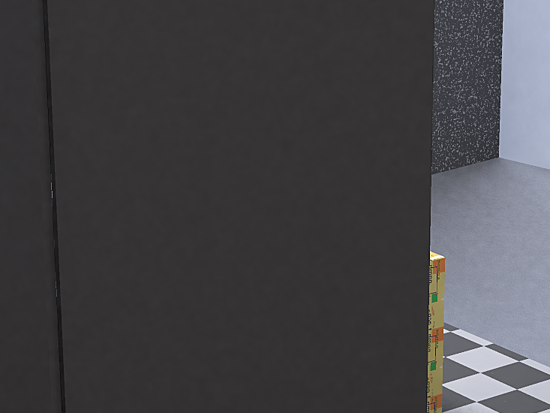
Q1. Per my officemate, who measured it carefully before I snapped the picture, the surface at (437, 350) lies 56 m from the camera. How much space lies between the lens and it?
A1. About 56.3 inches, going by the photo. Is 56 m a typo?

